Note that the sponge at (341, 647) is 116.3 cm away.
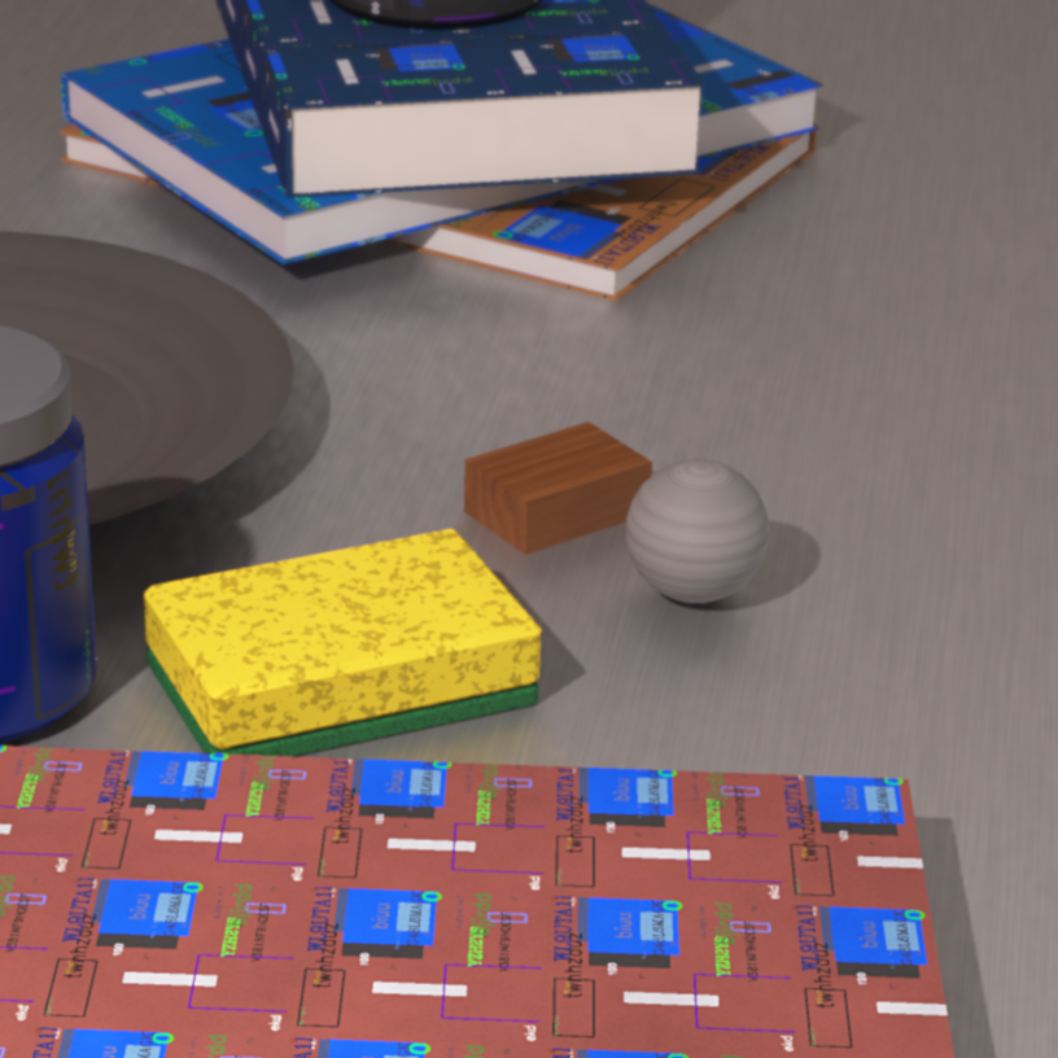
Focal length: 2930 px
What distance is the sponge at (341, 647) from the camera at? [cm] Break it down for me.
Depth = 116.3 cm (your figure)
No estimate is needed, so the answer is 116.3 cm.
